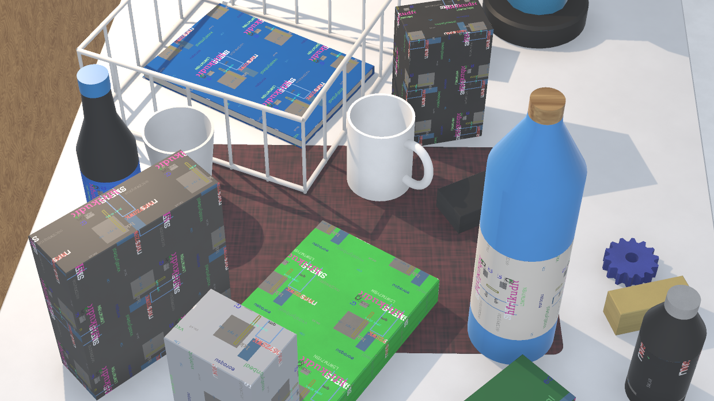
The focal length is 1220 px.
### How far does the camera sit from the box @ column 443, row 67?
135.2 centimetres

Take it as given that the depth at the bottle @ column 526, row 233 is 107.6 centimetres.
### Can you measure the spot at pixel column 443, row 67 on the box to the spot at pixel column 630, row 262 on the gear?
29.5 centimetres

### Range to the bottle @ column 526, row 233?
107.6 centimetres

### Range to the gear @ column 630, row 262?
128.6 centimetres

